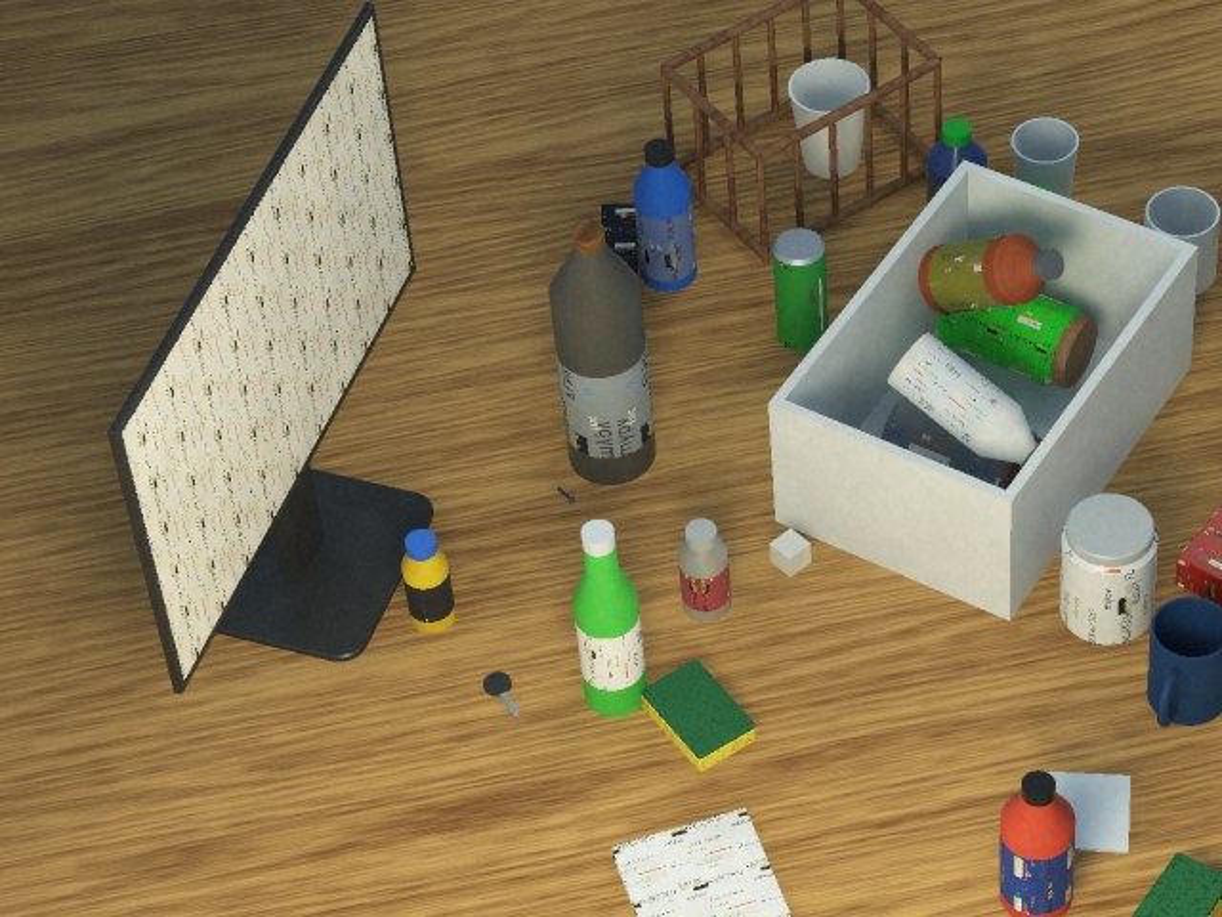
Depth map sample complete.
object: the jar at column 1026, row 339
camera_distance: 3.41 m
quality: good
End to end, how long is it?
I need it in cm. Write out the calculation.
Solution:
Depth = 341.0 cm (as stated)
Endpoints: (972, 311), (1089, 357)
Size in pixels = √((1089 - 972)² + (357 - 311)²) = 126 px
Focal length ≈ 3690 px
Actual size = depth × size in pixels / focal length = 341.0 × 126 / 3690 = 11.6 cm
